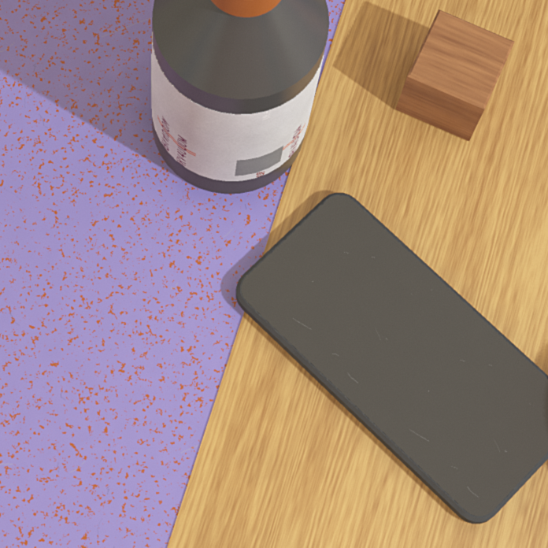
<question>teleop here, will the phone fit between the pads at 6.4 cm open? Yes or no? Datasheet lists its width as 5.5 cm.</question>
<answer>Yes.</answer>
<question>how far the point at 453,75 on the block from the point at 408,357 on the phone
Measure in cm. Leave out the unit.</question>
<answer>9.6</answer>
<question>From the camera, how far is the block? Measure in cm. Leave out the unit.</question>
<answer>52.4</answer>
